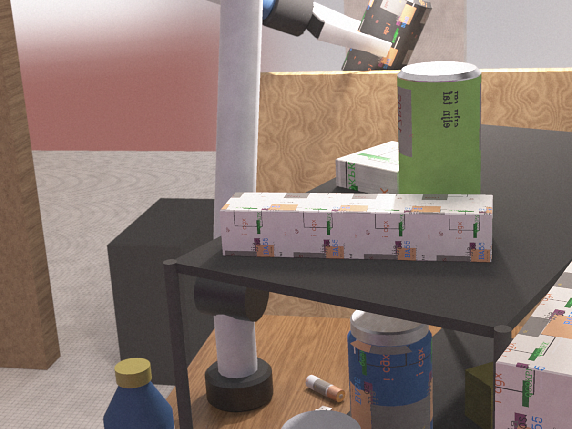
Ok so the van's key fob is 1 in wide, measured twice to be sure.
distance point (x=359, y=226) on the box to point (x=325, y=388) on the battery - 15.4 in
